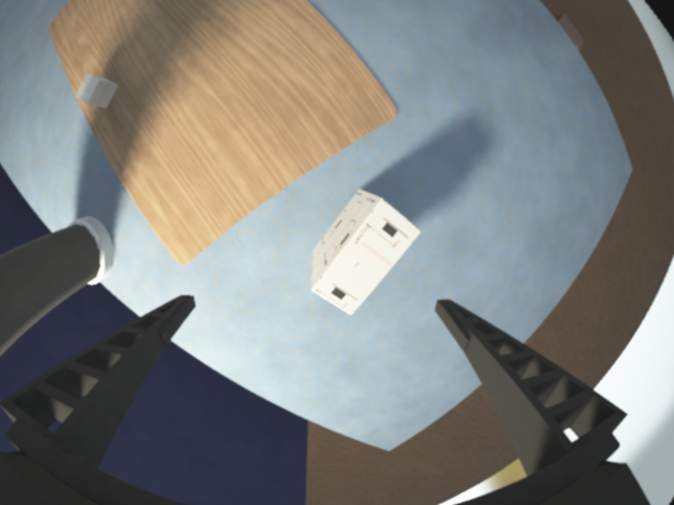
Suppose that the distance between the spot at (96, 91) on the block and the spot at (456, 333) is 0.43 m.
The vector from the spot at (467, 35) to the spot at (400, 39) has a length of 0.105 m.
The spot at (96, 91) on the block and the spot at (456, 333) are 0.43 m apart.
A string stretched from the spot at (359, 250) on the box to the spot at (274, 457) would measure 0.726 m.
